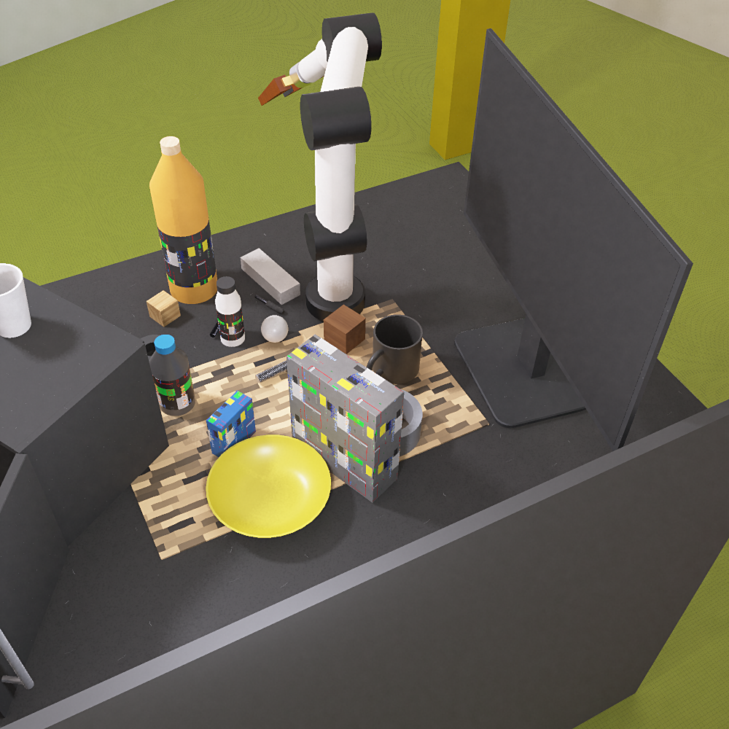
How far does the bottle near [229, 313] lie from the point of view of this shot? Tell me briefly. About 57.5 in from the camera.
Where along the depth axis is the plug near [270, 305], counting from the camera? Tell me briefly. 62.1 in, roughly.
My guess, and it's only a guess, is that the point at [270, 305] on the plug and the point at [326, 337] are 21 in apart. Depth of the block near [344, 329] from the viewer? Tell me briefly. 58.2 in or so.
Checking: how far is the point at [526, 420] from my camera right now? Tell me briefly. The depth is 55.4 in.
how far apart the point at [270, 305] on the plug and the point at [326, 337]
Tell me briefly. Roughly 5.2 in.
